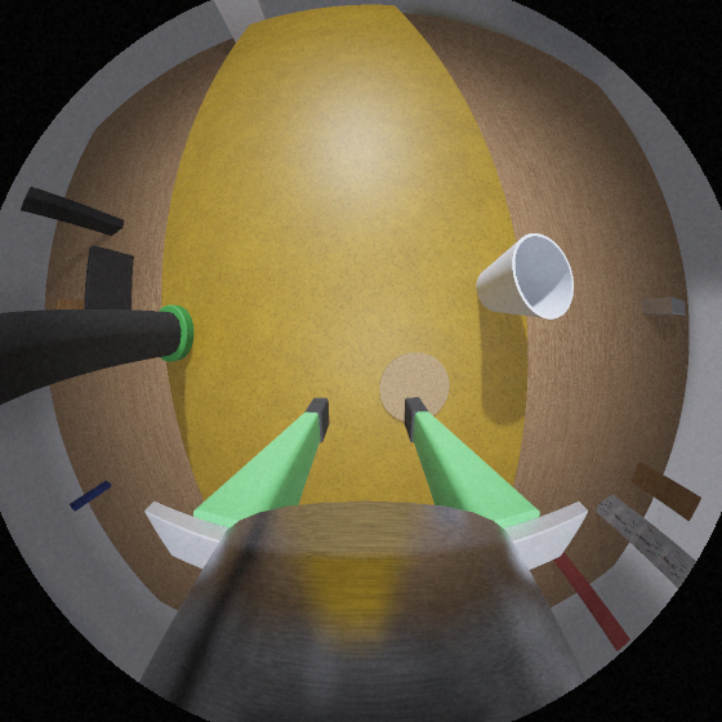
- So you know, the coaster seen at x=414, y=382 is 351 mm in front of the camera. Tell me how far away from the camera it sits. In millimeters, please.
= 351
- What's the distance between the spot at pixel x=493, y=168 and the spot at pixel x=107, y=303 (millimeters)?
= 2232
